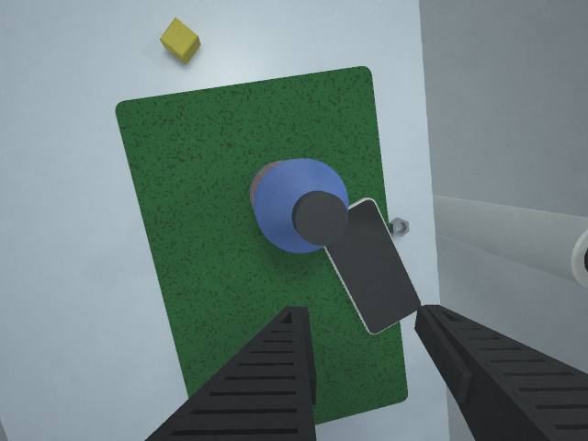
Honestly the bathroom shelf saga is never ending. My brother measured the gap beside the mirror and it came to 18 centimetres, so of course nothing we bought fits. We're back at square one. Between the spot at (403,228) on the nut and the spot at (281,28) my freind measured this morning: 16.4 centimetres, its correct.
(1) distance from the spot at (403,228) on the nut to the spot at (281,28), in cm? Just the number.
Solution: 16.4
